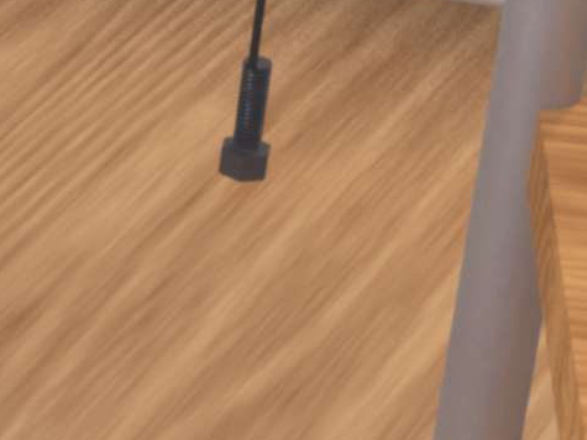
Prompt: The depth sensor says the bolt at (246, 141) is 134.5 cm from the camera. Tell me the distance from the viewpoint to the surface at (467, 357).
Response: 110.3 cm

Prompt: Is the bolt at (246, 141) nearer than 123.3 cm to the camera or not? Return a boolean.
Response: false

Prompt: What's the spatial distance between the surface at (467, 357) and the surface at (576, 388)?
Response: 16.5 cm

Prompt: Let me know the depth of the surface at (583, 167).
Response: 104.2 cm

